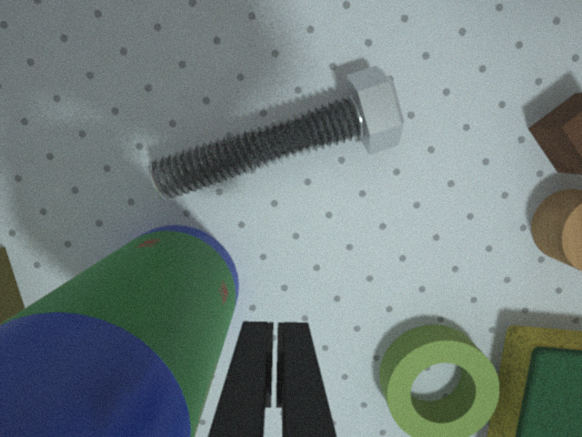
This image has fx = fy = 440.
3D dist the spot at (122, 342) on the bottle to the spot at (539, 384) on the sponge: 0.188 meters.
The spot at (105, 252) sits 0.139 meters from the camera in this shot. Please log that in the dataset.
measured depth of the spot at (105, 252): 0.139 meters.
